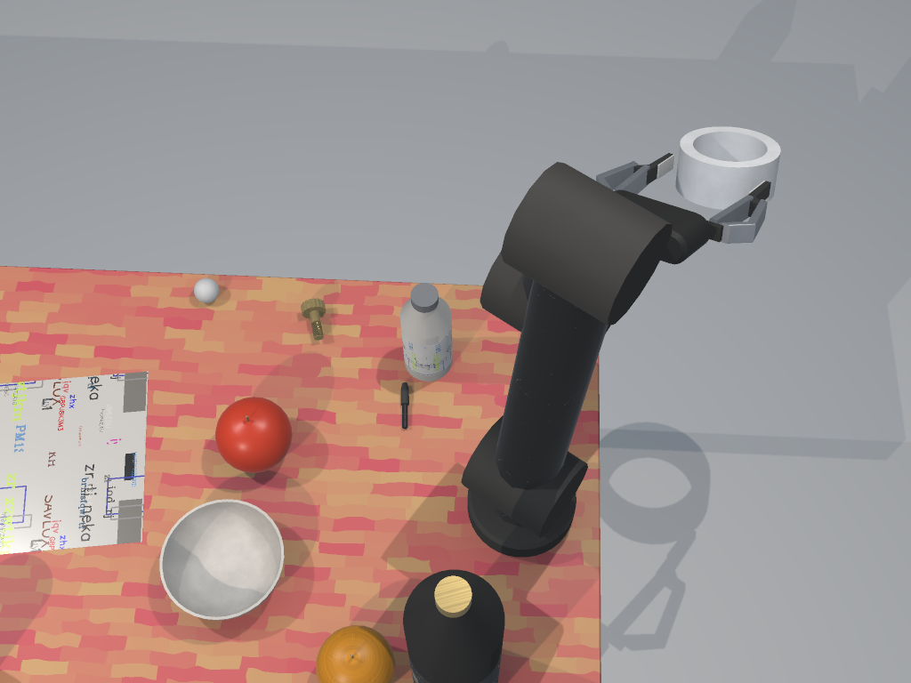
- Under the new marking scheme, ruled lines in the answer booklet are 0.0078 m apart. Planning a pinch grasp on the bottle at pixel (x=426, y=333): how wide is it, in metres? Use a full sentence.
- The physical width of the bottle at pixel (x=426, y=333) comes out to 0.05 m.
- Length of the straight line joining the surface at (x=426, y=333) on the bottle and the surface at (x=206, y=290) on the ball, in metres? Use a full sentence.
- In the real scene, the surface at (x=426, y=333) on the bottle and the surface at (x=206, y=290) on the ball are separated by 0.3 m, point to point.
